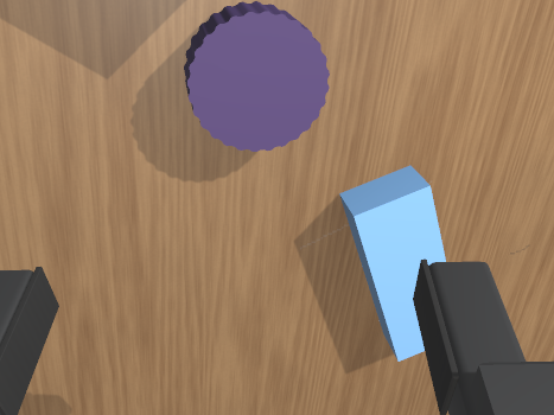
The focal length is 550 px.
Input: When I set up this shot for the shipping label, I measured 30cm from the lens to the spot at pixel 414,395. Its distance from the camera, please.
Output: 30cm
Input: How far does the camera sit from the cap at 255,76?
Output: 17.6cm
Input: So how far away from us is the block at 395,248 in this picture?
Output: 22.2cm
